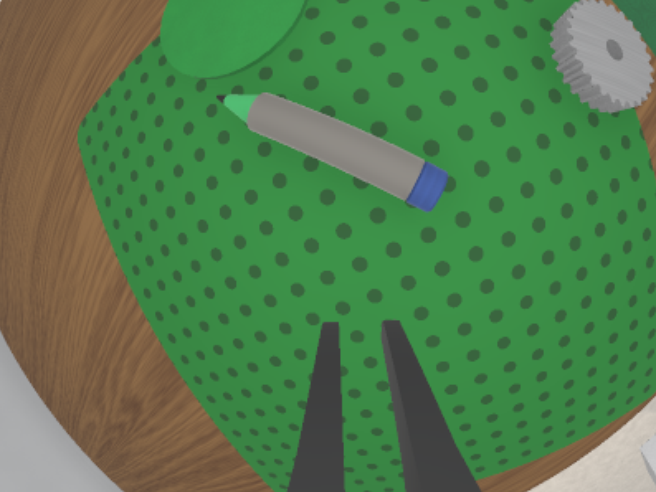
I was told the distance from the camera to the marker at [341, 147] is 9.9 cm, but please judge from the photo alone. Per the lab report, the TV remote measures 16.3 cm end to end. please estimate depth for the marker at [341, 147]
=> about 11.3 cm
